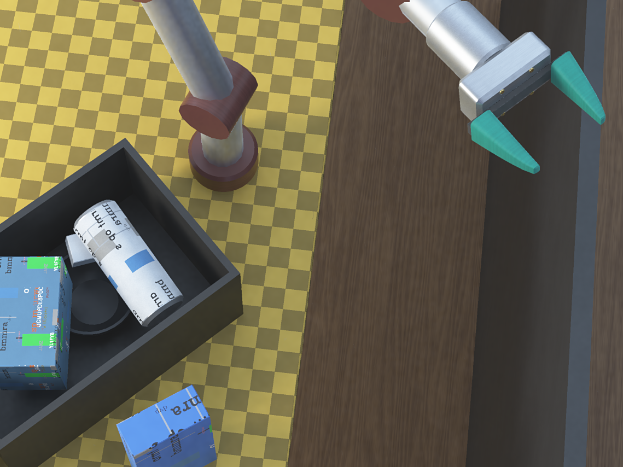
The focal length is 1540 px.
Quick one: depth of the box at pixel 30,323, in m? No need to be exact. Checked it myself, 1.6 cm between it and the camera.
1.6 cm can't be right. It looks like about 1.6 metres.
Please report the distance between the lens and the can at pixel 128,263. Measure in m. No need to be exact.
1.6 metres
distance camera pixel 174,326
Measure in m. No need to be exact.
1.6 metres
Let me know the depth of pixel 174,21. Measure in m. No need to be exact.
1.5 metres
